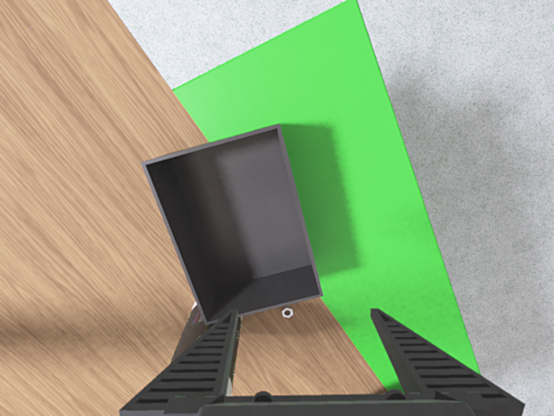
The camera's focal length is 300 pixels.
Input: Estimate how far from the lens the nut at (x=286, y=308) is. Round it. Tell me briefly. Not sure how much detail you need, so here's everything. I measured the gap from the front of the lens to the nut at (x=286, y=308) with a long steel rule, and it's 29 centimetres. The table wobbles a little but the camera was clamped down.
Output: You said it's 29 centimetres.
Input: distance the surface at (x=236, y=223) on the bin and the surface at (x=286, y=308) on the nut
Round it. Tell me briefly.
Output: 10 centimetres
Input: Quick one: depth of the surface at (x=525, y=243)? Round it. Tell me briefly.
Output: It's 129 centimetres away.
